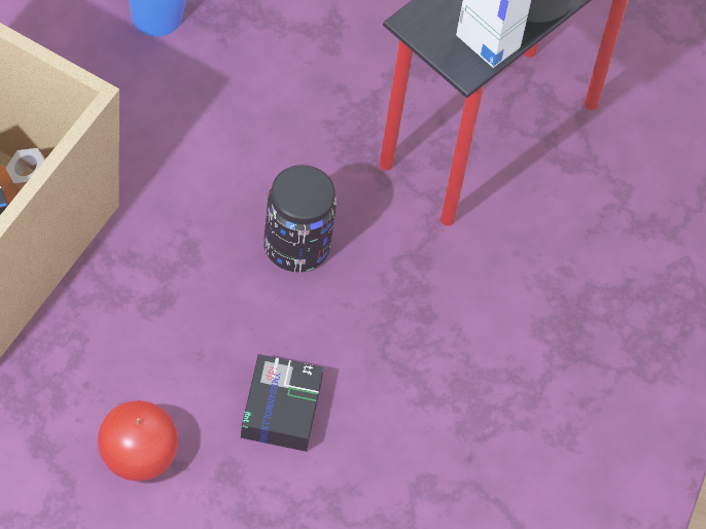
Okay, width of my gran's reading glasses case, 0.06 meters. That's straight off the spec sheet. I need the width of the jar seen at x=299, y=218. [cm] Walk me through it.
Depth ≈ 268.0 cm
Opposite edges: (267, 215), (333, 221)
Size in pixels = √((333 - 267)² + (221 - 215)²) = 66 px
Focal length ≈ 2670 px
Actual size = depth × size in pixels / focal length = 268.0 × 66 / 2670 = 6.6 cm
